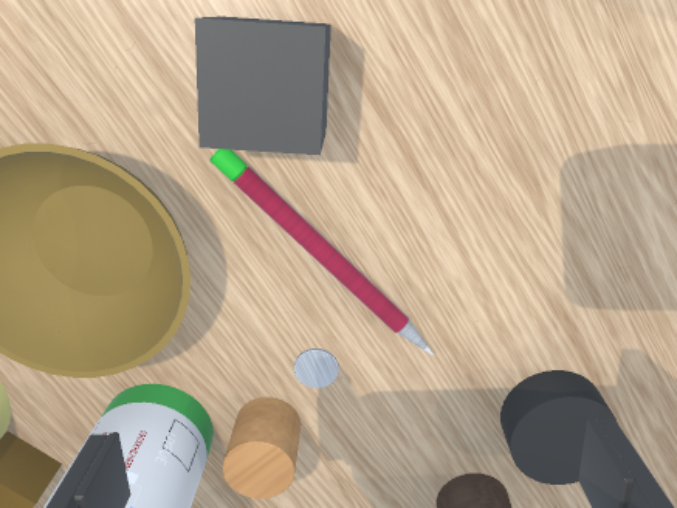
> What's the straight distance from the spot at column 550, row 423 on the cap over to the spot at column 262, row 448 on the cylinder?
About 0.131 m, straight-line.
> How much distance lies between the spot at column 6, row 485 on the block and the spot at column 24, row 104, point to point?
Approximately 0.176 m.
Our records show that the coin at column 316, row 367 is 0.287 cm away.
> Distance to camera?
0.287 cm can't be right. It looks like about 0.287 m.
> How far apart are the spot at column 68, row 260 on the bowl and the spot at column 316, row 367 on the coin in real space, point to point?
roughly 0.121 m
